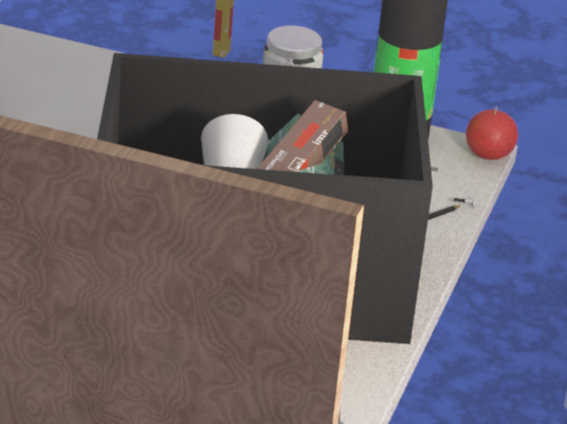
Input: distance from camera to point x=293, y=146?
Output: about 223 cm
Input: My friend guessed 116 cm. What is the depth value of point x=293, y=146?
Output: about 223 cm
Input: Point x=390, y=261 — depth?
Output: about 214 cm
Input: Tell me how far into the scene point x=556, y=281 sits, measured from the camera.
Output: about 383 cm
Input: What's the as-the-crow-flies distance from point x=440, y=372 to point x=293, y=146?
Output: about 140 cm
